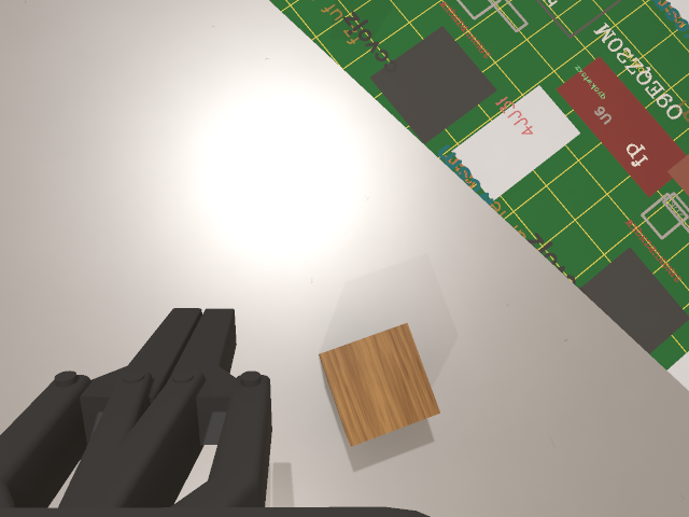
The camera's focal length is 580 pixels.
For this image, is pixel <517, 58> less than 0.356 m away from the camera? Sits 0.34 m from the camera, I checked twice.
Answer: Yes.
